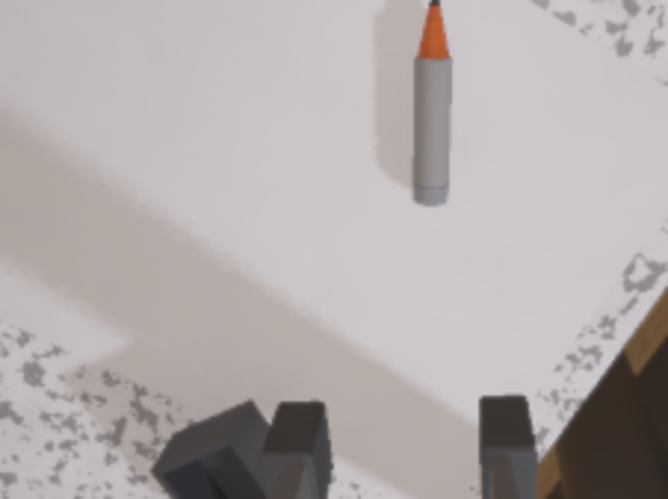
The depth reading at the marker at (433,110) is 37.8 centimeters.
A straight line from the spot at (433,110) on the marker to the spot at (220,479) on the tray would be 27.2 centimeters long.
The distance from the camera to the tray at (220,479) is 49.1 centimeters.
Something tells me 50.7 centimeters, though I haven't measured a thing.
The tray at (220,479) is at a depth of 49.1 centimeters.
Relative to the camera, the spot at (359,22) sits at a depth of 39 centimeters.
